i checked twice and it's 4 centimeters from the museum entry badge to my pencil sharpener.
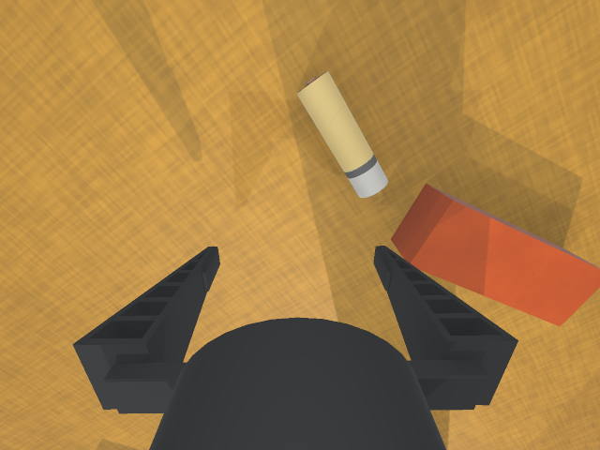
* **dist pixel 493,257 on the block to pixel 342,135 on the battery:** 11 centimeters
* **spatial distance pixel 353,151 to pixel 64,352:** 26 centimeters
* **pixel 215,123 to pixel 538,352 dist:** 29 centimeters
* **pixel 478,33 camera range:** 14 centimeters
